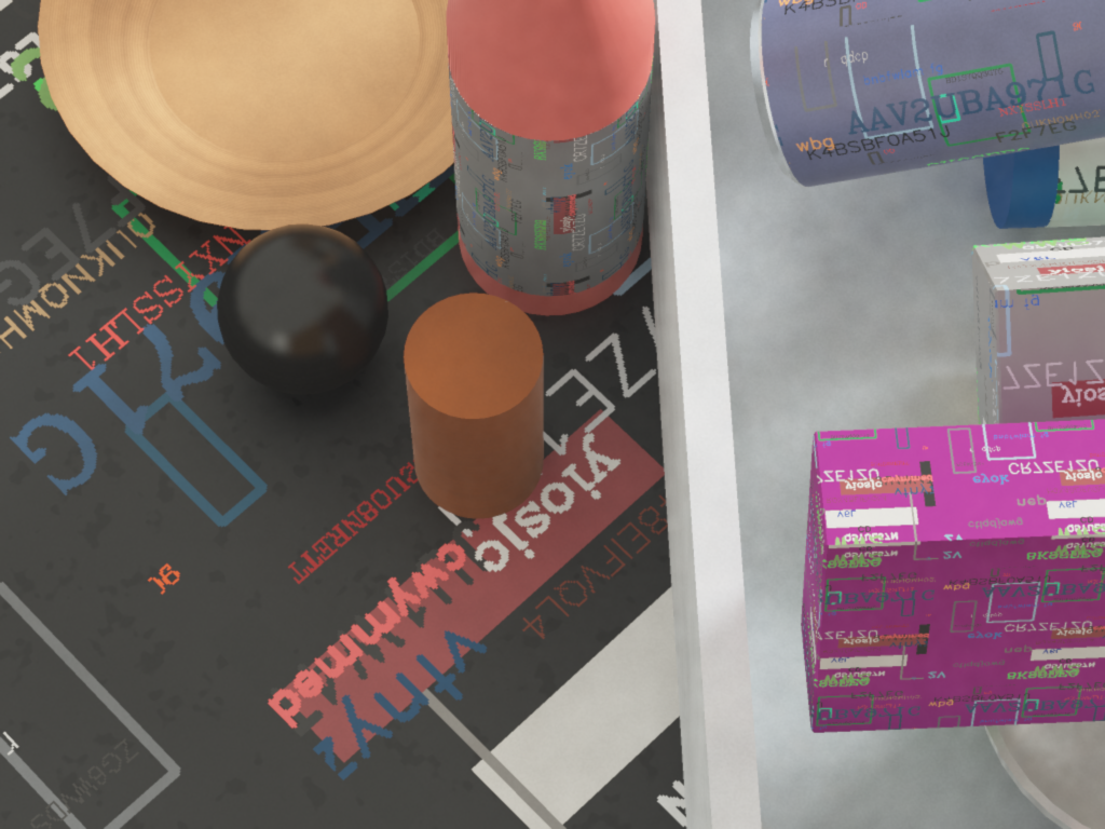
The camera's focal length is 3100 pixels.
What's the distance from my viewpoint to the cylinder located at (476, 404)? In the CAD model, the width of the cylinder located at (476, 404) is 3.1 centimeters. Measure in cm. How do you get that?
Physical span ≈ 3.1 cm (from the question)
Opposite edges: (409, 408), (543, 404)
Span in pixels = sqrt((543 - 409)^2 + (408 - 404)^2) = 134 px
Distance from the camera = focal length * physical span / span in pixels = 3100 * 3.1 / 134 = 71.7 cm
